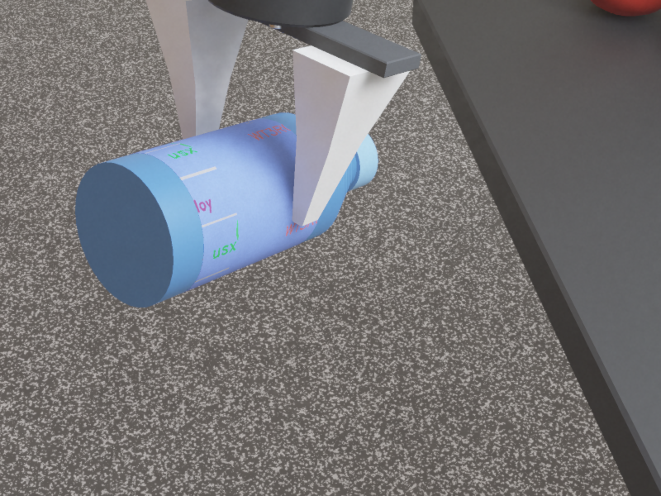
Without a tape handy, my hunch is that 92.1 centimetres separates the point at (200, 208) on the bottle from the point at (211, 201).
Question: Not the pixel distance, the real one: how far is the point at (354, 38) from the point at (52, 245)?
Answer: 181.8 centimetres.

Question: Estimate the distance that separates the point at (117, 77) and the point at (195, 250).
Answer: 237.6 centimetres.

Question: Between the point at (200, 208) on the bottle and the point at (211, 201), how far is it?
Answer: 0.6 centimetres.

